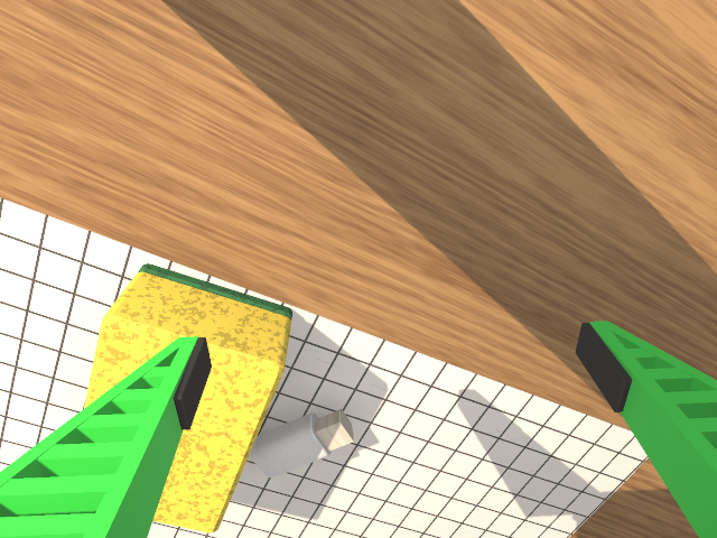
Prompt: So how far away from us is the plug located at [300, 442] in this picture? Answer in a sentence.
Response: The depth is 227 millimeters.

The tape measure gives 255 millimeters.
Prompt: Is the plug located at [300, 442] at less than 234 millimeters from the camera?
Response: no

